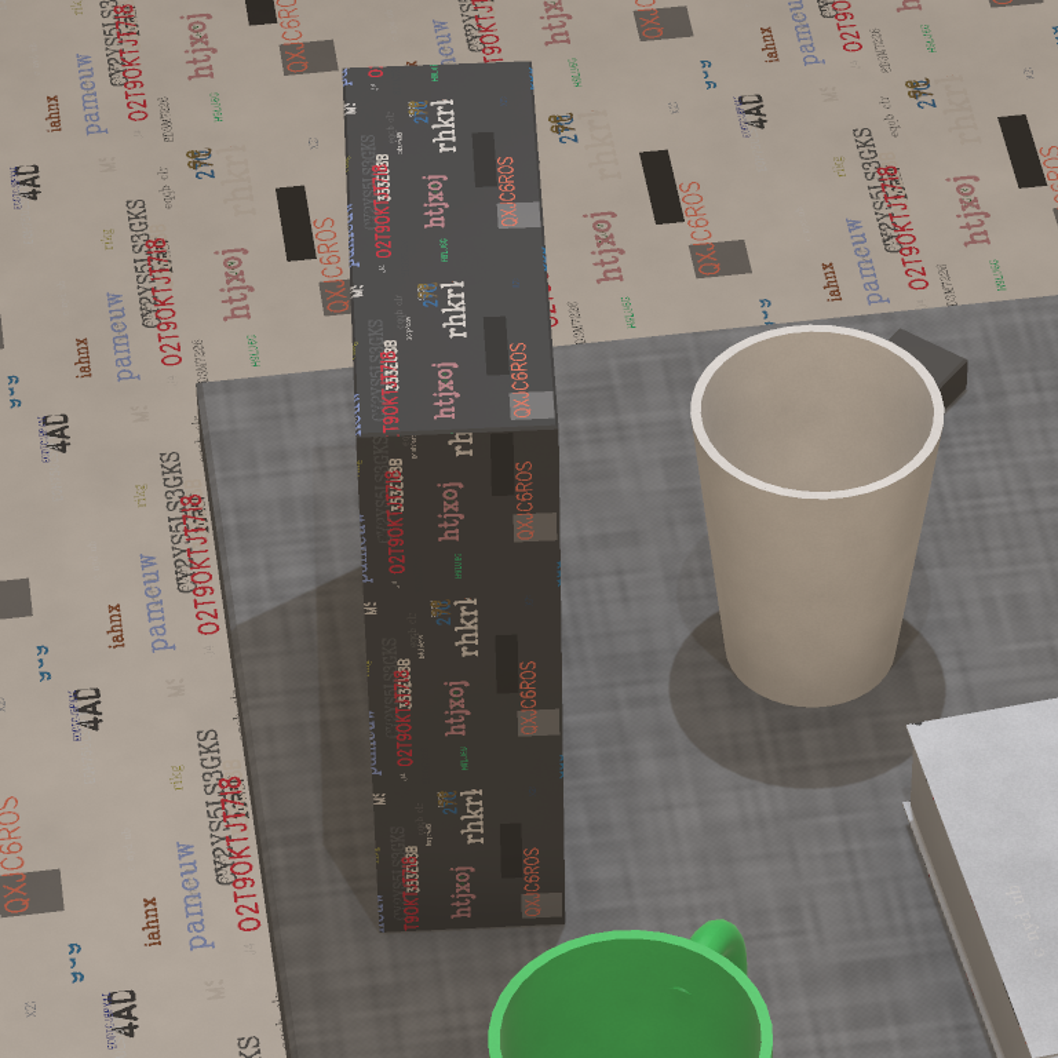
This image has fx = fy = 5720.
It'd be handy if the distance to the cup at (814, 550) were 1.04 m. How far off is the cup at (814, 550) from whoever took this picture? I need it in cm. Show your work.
Actual size ≈ 6.5 cm
Edge pixels: (708, 530), (926, 499)
Size in the image = √((926 - 708)² + (530 - 499)²) = 220 px
Depth = focal length × actual size / size in the image = 5720 × 6.5 / 220 = 169.0 cm
